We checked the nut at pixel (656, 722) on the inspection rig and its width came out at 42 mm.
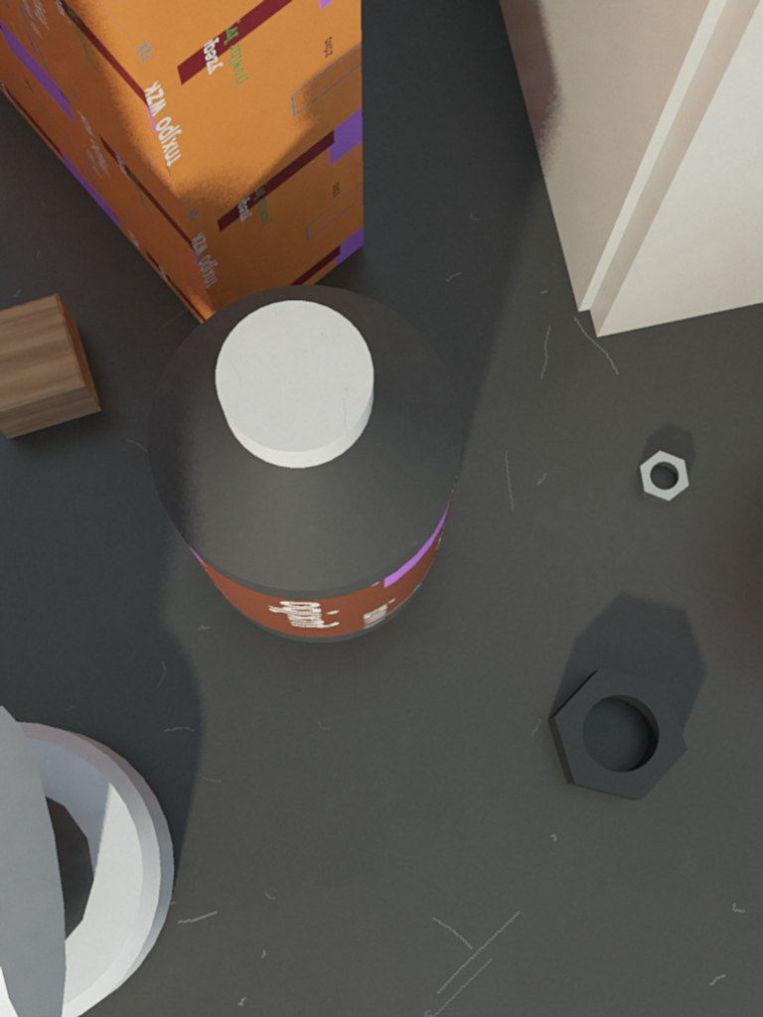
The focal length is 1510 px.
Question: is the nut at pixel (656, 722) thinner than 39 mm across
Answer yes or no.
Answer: No.

